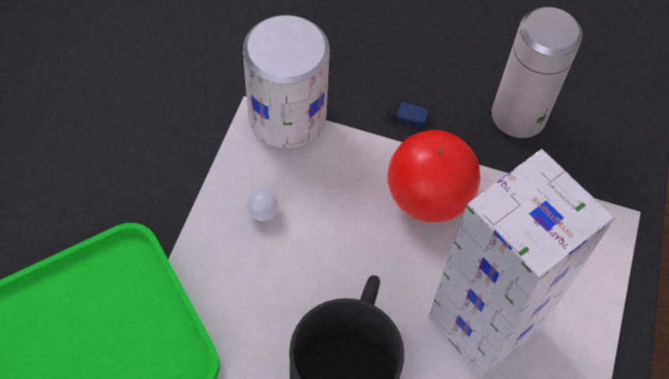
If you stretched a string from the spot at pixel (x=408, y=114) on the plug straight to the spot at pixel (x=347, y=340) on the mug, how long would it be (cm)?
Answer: 23.3
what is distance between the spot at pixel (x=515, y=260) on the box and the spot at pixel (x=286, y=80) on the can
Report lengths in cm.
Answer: 26.8
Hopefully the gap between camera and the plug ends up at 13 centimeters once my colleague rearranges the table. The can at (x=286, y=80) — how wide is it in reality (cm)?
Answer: 7.1
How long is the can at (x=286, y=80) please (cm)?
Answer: 12.5
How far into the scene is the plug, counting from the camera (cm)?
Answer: 85.4
